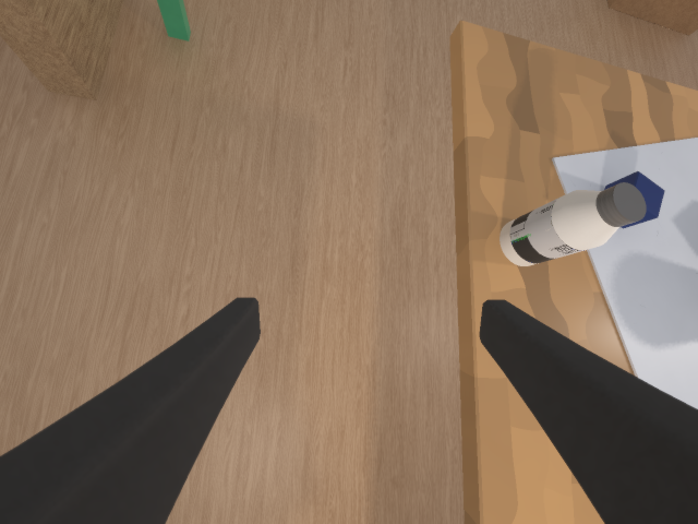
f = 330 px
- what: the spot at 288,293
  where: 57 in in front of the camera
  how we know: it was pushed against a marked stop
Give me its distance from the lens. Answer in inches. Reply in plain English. The depth is 57 in.
